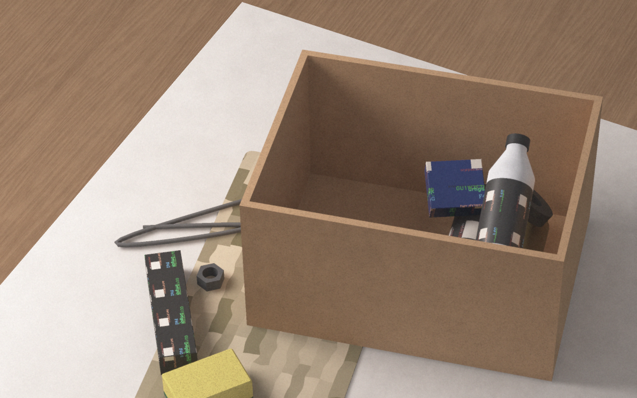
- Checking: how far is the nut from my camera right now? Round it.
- 269 centimetres
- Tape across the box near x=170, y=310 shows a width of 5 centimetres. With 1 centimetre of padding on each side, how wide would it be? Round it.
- 7 centimetres
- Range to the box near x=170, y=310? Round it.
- 269 centimetres
